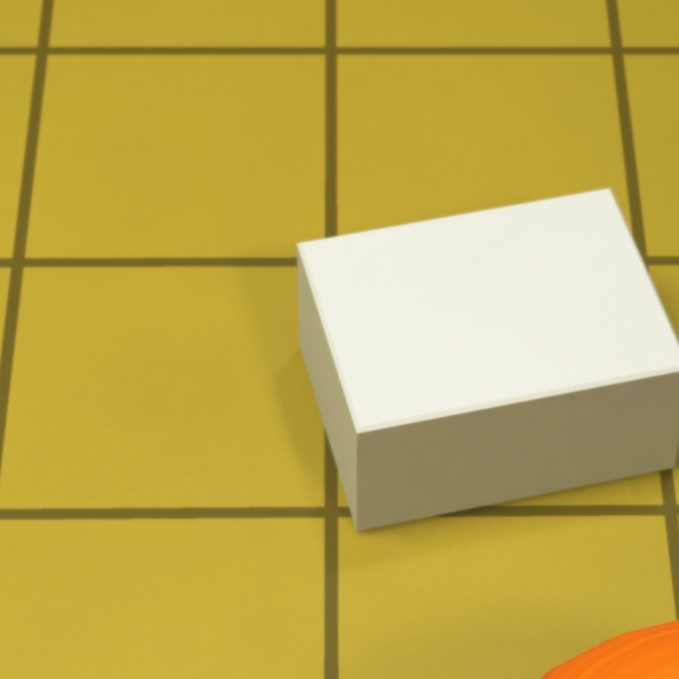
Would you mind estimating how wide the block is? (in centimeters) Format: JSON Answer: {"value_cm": 5.2}
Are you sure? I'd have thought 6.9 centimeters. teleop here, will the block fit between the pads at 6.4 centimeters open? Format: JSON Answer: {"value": true}
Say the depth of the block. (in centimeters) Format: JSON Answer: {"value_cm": 32.9}
